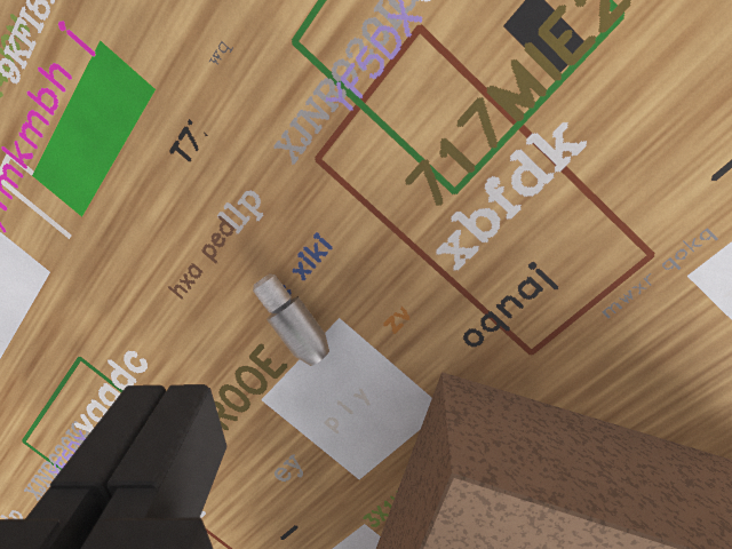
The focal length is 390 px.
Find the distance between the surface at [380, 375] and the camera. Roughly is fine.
The camera is 0.16 m from the surface at [380, 375].
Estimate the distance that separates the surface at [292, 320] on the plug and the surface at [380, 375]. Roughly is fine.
approx 0.05 m
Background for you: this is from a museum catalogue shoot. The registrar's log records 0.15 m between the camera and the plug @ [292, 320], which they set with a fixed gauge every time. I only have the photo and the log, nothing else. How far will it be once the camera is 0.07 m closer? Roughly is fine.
It works out to 0.08 m.
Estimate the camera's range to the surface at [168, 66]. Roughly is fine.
Depth: 0.14 m.
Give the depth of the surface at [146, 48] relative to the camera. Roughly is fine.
0.14 m.
